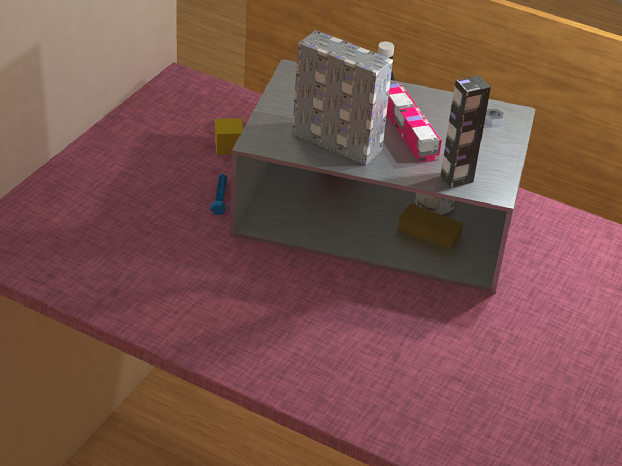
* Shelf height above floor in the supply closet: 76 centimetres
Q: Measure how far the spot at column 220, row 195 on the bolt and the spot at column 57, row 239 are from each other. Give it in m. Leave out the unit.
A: 0.31
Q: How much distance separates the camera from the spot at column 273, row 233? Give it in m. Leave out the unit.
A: 2.3
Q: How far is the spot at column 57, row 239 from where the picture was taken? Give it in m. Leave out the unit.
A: 2.26
